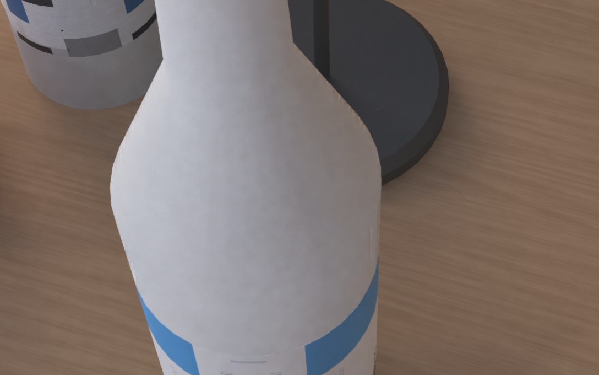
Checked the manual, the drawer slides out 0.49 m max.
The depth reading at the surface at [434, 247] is 0.54 m.
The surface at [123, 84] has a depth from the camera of 0.58 m.
